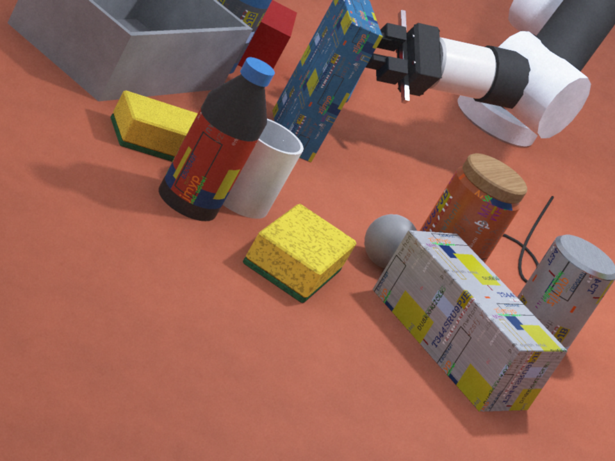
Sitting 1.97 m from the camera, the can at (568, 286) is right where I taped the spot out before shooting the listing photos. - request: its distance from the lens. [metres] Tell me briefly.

That's 1.97 m.

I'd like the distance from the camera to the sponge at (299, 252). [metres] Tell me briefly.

1.83 m from the camera.

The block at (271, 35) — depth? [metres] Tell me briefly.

It's 2.28 m away.

